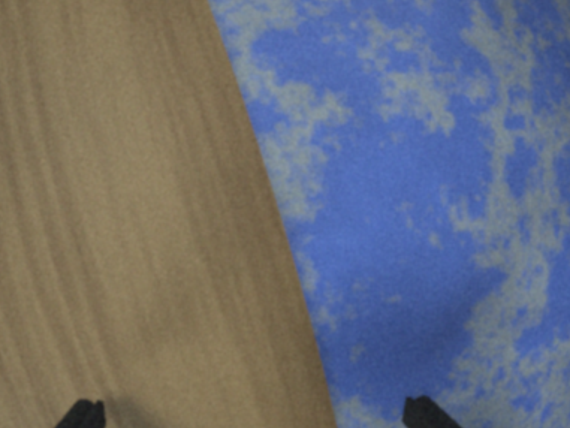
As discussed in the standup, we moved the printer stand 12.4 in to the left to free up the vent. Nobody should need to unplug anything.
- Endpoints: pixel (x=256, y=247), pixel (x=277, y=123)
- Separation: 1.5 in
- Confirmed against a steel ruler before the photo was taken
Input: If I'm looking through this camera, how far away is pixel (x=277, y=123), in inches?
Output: 4.6 in
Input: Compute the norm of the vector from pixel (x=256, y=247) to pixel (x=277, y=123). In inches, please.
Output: 1.5 in
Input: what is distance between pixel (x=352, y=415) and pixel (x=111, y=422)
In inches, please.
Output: 3.2 in
